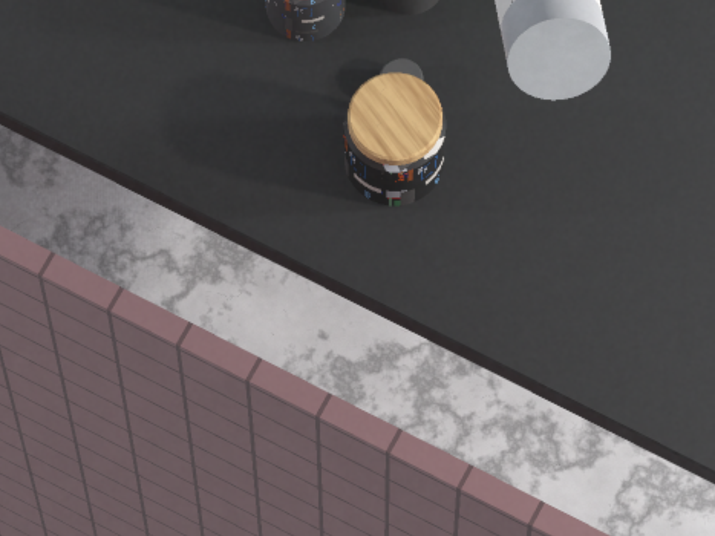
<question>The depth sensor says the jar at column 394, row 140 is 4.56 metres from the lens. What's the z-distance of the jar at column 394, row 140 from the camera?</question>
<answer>4.56 metres</answer>
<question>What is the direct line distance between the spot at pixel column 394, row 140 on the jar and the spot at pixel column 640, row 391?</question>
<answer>0.38 metres</answer>
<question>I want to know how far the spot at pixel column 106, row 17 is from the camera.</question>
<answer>4.76 metres</answer>
